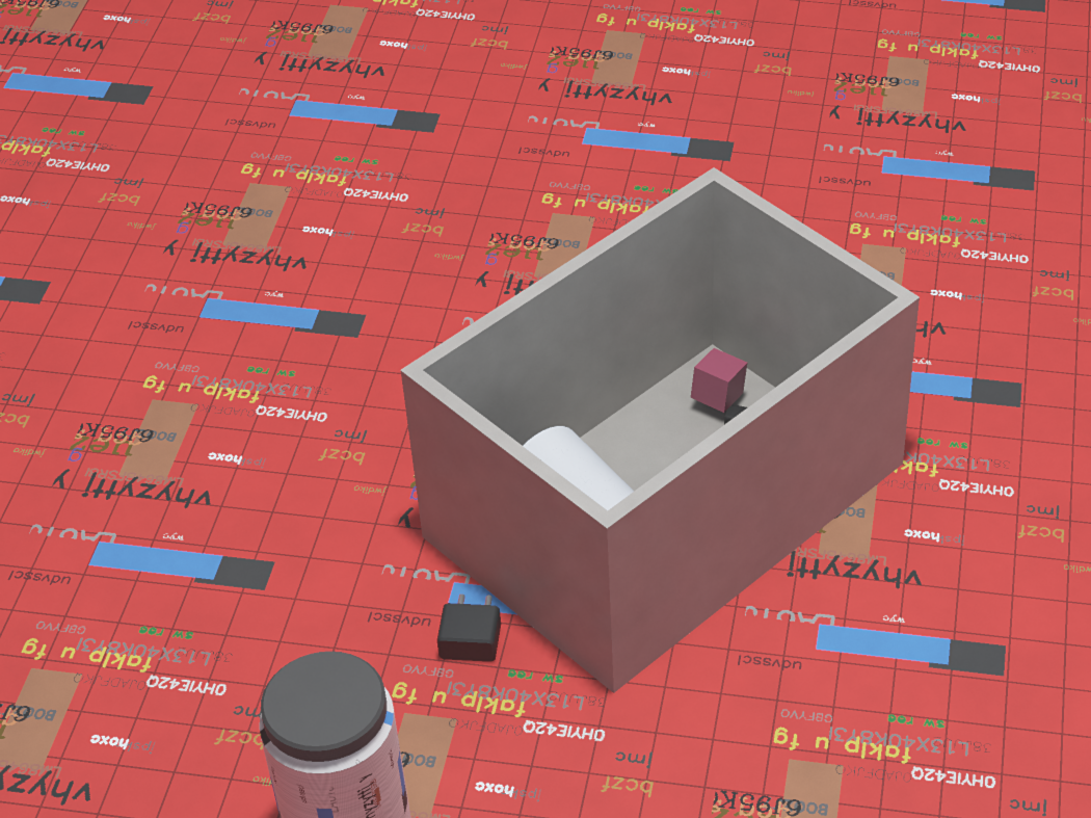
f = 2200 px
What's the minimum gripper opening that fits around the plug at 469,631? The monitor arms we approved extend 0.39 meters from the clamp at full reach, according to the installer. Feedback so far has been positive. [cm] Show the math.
Distance ≈ 150.5 cm
Opposite edges: (440, 625), (499, 630)
Span in pixels = √((499 - 440)² + (630 - 625)²) = 59 px
Real span = distance · span in pixels / focal length = 150.5 · 59 / 2200 = 4.0 cm
